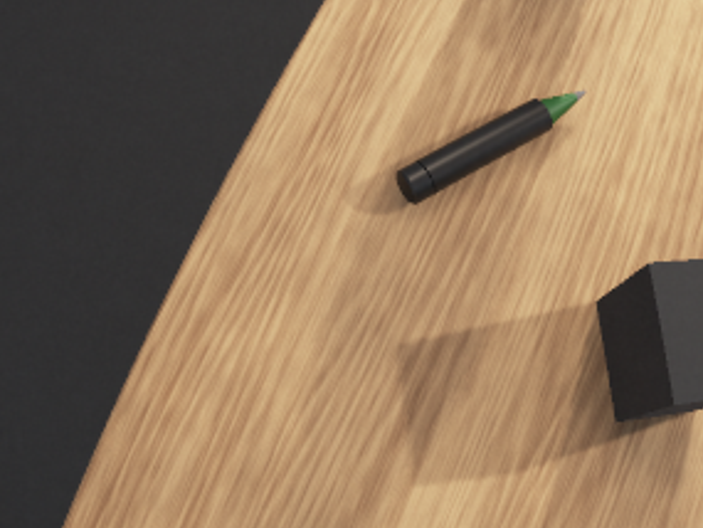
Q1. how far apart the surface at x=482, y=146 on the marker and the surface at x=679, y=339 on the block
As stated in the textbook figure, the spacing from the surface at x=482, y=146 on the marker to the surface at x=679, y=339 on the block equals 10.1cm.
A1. 10.1cm

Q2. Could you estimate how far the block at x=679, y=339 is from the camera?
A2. 23.6cm

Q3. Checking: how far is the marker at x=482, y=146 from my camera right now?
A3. 29.1cm

